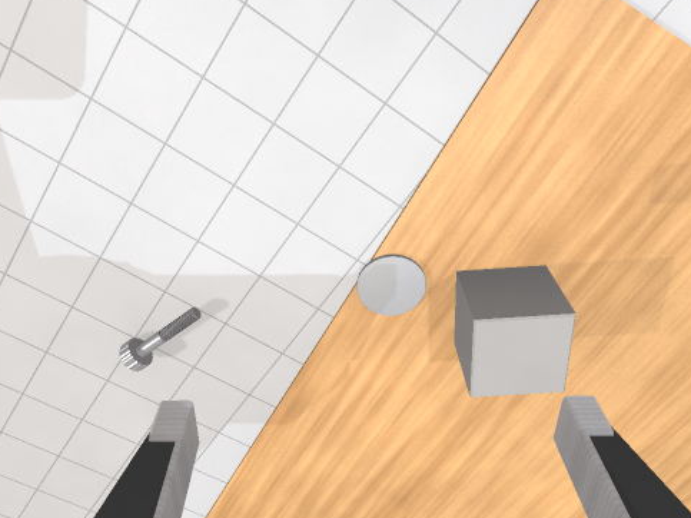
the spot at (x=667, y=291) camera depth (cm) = 22
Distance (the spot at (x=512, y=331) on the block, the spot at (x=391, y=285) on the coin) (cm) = 5
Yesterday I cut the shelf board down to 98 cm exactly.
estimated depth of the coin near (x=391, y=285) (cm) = 22
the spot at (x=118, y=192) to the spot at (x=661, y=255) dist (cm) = 19
